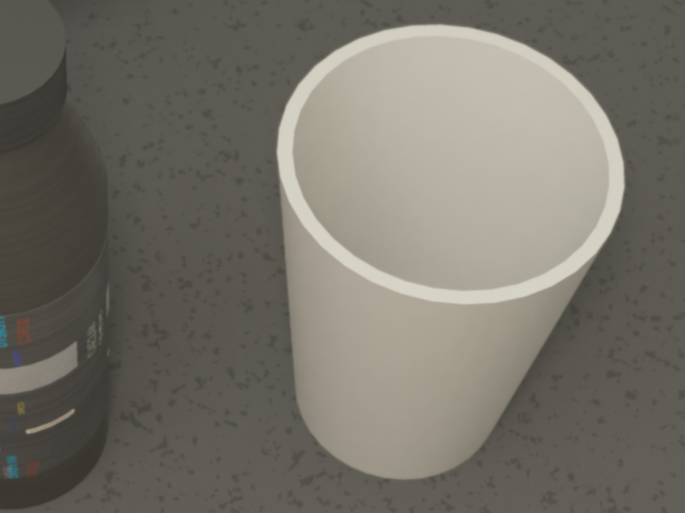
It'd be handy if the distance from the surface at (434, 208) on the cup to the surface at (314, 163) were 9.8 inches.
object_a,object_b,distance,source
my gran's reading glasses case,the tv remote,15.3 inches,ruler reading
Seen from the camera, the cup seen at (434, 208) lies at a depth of 18 inches.
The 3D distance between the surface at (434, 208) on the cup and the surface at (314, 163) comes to 1.7 inches.
